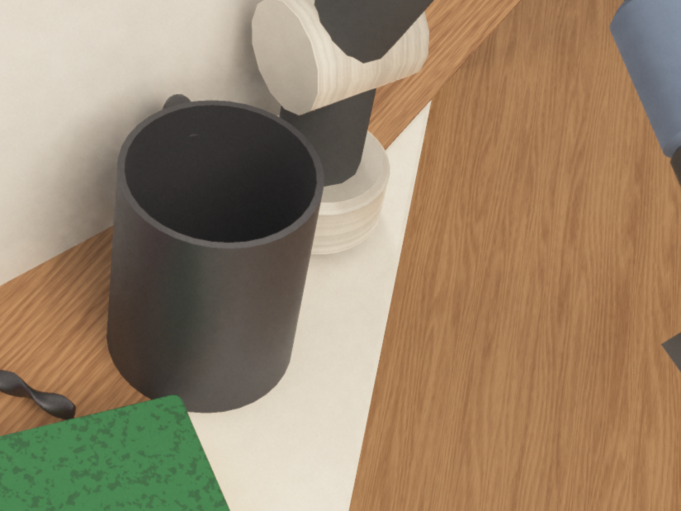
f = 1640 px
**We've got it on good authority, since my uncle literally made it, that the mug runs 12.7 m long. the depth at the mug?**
Around 65.3cm

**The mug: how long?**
I think there's been a mix-up: it looks like 12.7cm, not 12.7 m.

